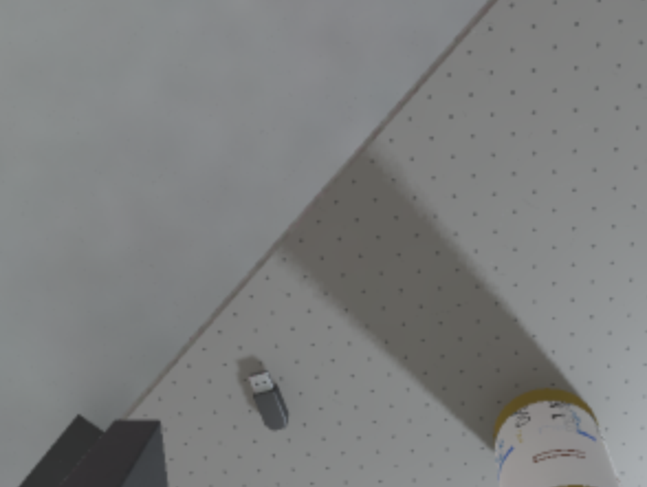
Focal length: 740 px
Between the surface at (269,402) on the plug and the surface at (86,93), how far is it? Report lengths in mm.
Straight line: 1071 mm.
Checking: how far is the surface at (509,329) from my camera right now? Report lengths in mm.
Depth: 440 mm.
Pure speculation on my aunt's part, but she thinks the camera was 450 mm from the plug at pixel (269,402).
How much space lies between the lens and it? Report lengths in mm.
469 mm from the camera.
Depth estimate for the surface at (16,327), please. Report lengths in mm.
Its depth is about 1585 mm.
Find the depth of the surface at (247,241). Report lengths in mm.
It's roughly 1450 mm from the lens.
